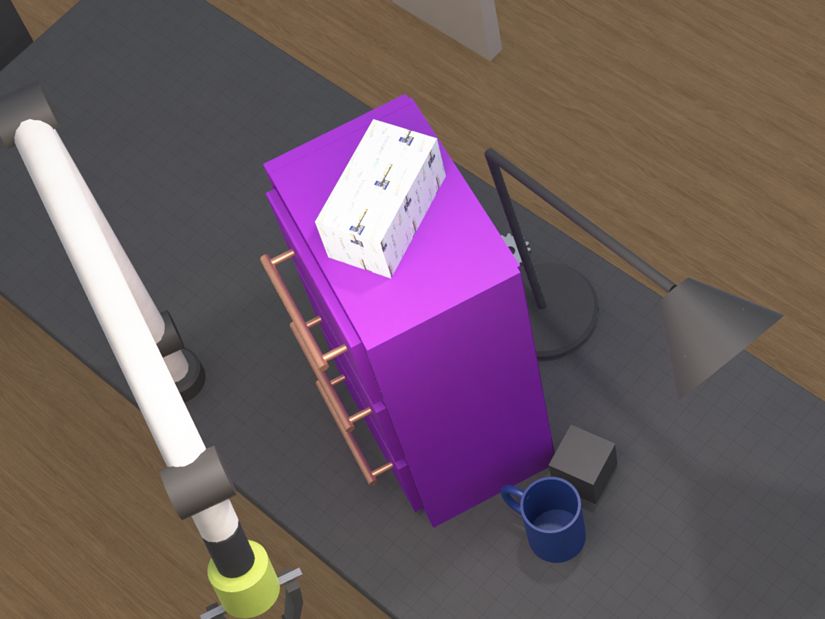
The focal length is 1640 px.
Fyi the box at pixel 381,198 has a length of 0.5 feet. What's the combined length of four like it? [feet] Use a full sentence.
It works out to 2 feet.
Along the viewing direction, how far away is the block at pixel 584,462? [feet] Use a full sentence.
Relative to the camera, the block at pixel 584,462 sits at a depth of 6.5 feet.
